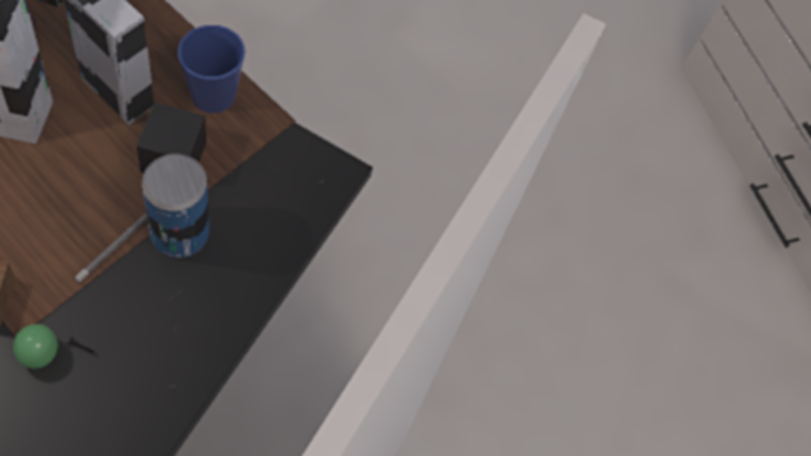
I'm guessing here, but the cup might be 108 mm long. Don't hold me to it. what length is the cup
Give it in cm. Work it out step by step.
Depth ~ 123.2 cm
Edges: (211, 25), (211, 112)
Size in the image = 112 - 25 = 87 px
Focal length ~ 1040 px
True size = depth * size in the image / focal length = 123.2 * 87 / 1040 = 10.3 cm
